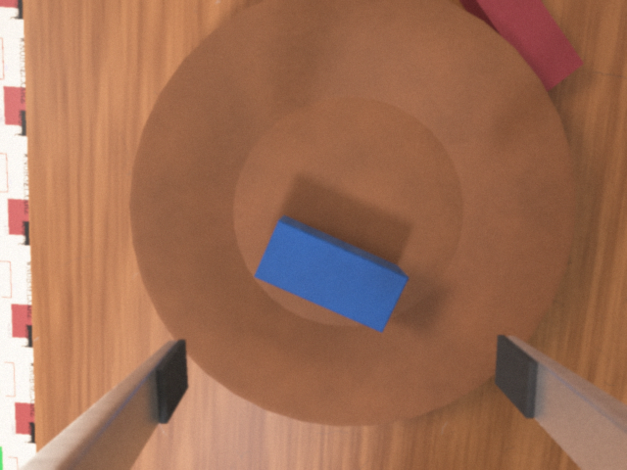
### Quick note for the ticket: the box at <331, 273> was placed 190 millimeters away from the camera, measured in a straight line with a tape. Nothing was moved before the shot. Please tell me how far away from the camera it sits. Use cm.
19 cm

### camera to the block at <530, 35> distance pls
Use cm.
19.6 cm

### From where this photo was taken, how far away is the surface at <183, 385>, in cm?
11.5 cm

